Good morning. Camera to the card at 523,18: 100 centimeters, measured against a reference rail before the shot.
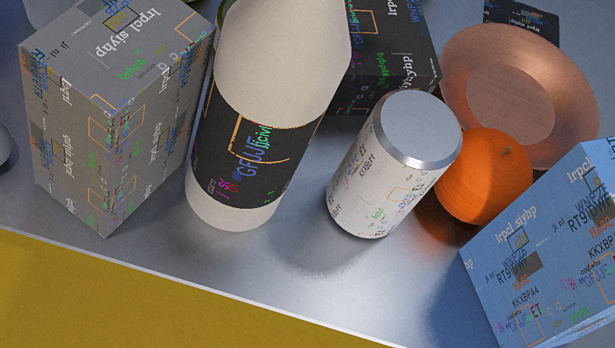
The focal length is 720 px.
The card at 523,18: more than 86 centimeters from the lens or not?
Yes
